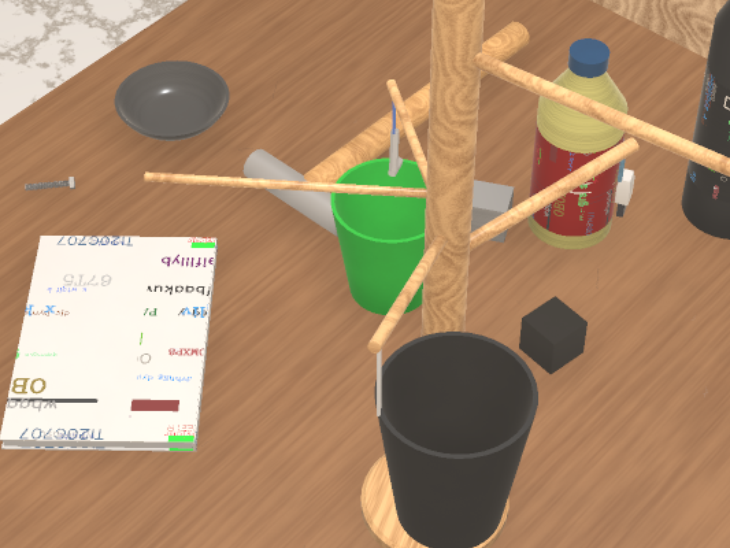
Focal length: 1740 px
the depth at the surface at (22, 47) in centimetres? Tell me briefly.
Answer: Looks like 305cm.
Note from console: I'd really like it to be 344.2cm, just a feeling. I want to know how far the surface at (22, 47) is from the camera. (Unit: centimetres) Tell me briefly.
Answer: Around 305cm.
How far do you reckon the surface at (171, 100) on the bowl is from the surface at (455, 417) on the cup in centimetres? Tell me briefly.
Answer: 57.2cm or so.
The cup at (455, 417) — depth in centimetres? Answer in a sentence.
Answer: It's roughly 103.8cm from the lens.
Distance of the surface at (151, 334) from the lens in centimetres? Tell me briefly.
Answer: Close to 131.5cm.
